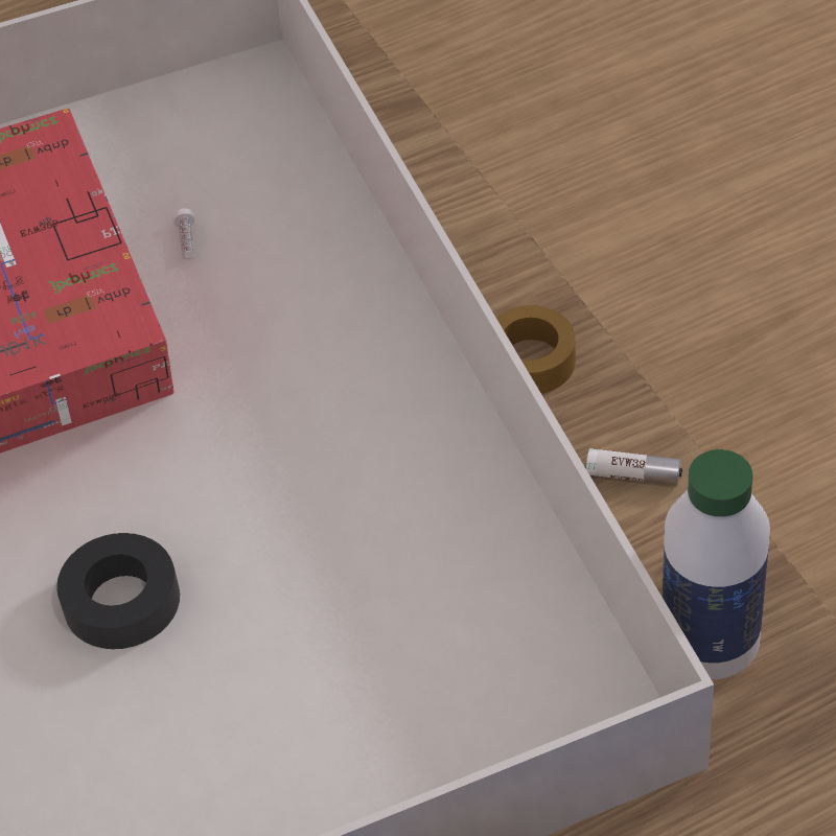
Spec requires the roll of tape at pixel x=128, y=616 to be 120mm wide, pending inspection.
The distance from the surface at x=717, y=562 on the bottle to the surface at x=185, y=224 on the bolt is 440mm.
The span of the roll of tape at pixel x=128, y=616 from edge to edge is 58mm.
